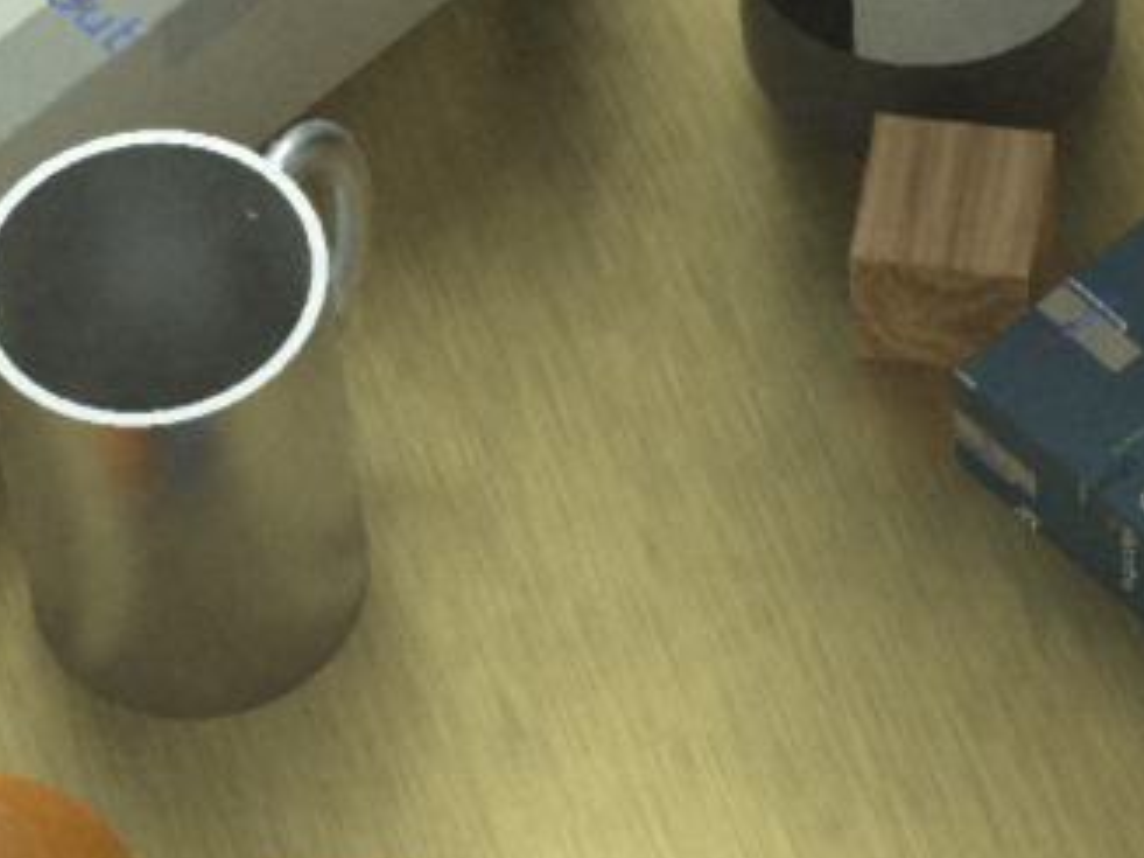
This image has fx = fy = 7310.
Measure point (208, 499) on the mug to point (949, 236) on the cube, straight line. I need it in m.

0.19 m

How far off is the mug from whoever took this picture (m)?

1.53 m

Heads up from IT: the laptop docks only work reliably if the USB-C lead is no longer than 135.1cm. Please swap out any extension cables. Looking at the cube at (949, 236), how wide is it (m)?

0.04 m

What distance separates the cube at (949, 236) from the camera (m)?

1.62 m

